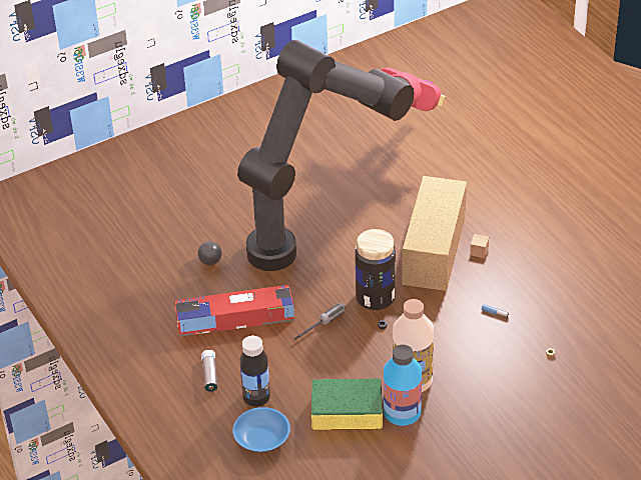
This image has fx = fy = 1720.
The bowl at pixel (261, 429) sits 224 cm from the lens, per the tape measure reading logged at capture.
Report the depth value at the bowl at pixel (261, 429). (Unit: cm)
224 cm.

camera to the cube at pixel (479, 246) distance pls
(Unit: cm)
Roughly 245 cm.

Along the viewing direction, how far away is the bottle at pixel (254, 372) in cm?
Roughly 223 cm.

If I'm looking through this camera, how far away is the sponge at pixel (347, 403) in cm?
Roughly 223 cm.

